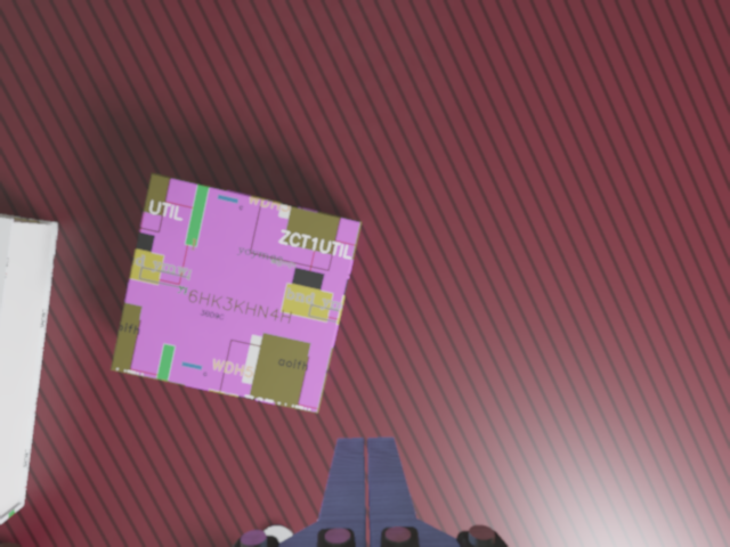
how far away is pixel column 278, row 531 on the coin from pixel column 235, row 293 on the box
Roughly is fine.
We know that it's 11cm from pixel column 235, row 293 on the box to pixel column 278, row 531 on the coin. 11cm
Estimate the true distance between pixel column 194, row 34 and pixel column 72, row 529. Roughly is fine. Approximately 22cm
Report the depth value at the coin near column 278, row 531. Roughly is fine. Approximately 21cm
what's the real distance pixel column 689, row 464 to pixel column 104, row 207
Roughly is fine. Approximately 28cm
